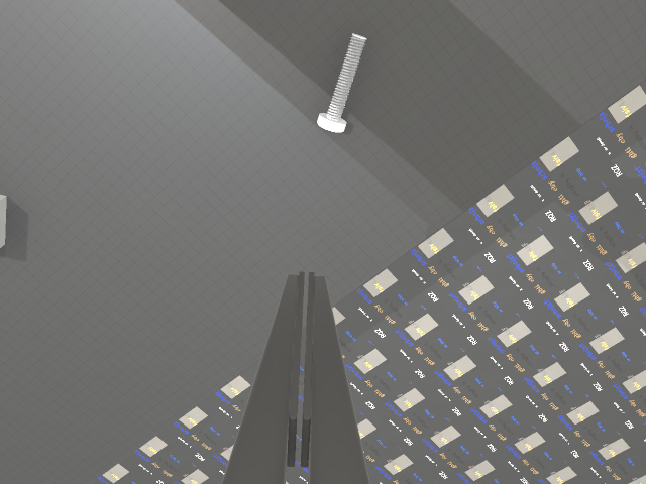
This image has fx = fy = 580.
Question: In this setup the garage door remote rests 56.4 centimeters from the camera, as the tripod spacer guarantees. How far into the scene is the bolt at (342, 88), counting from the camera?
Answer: 37.1 centimeters from the camera.

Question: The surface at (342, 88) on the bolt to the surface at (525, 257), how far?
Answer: Around 101.1 centimeters, point to point.

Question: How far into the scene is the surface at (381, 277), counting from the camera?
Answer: Maybe 130.7 centimeters.

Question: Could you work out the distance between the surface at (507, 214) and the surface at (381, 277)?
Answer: It comes to 30.4 centimeters.

